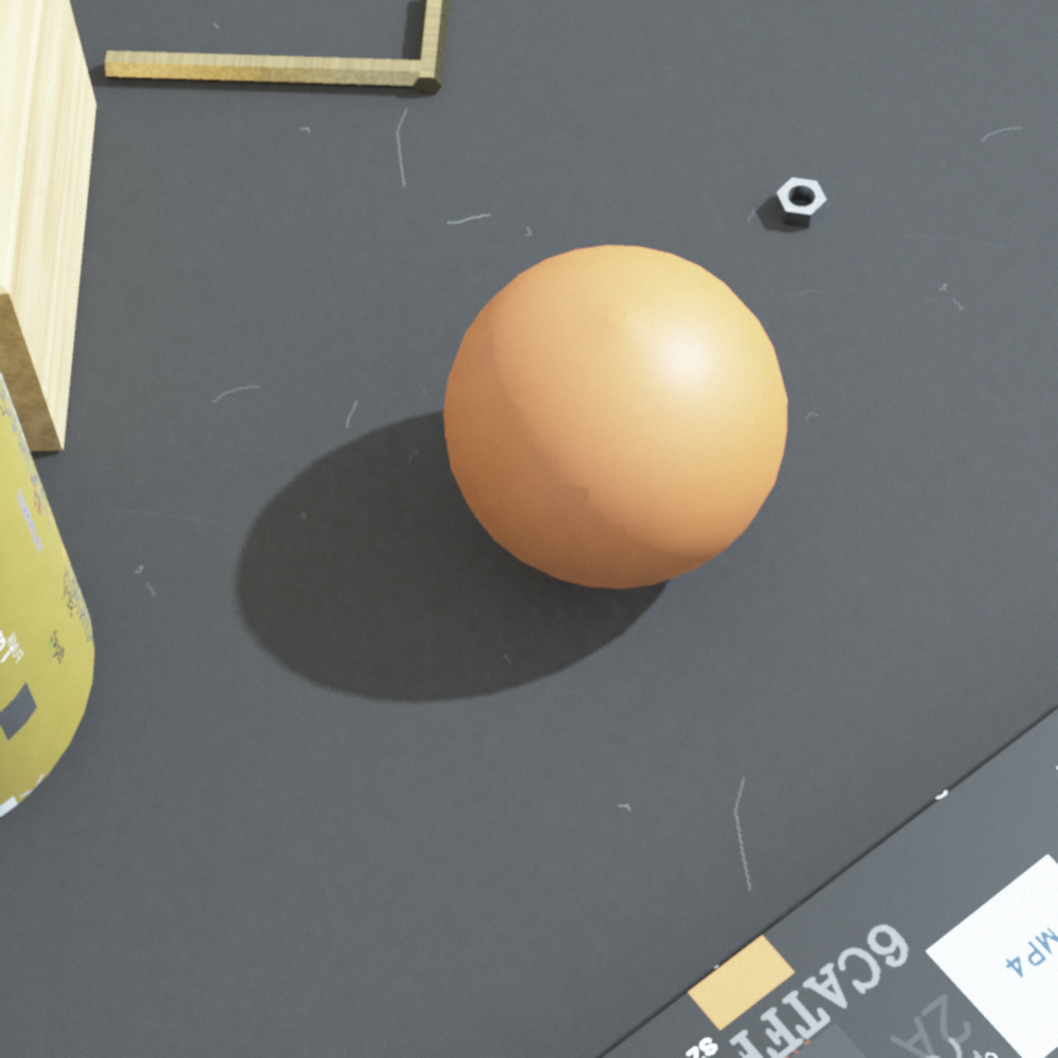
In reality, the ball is 6 centimetres wide.
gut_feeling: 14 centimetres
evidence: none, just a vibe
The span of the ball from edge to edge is 6 centimetres.
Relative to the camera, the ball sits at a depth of 42 centimetres.
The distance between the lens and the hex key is 54 centimetres.
